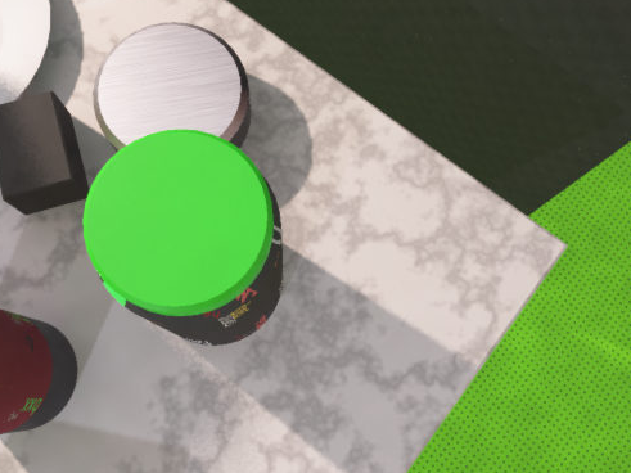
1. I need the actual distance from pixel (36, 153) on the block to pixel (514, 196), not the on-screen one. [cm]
47.8
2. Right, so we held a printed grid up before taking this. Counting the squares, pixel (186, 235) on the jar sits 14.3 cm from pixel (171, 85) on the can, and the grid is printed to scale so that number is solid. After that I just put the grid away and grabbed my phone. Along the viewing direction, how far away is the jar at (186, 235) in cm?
22.9
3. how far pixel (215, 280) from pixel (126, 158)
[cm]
5.4
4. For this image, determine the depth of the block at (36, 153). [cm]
33.5
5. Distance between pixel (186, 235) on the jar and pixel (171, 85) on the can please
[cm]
14.3
